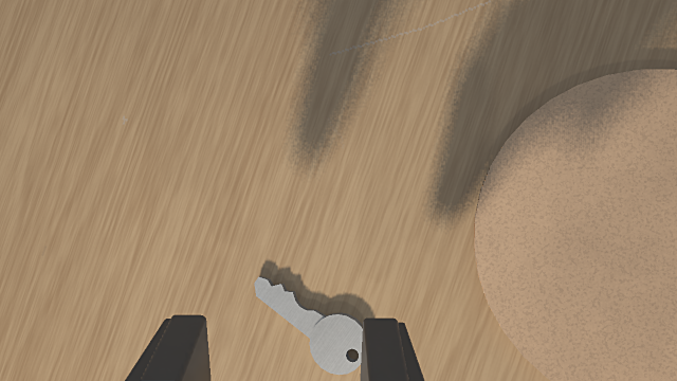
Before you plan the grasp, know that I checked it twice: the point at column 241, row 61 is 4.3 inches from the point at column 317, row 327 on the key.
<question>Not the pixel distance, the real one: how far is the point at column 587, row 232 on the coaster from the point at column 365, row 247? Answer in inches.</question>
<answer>roughly 3 inches</answer>
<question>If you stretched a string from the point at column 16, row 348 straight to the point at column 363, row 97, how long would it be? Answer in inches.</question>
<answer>roughly 7.1 inches</answer>
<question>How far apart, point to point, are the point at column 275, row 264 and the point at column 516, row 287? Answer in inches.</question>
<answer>roughly 3.5 inches</answer>
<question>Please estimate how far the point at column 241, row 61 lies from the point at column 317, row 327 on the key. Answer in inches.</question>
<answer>4.3 inches</answer>
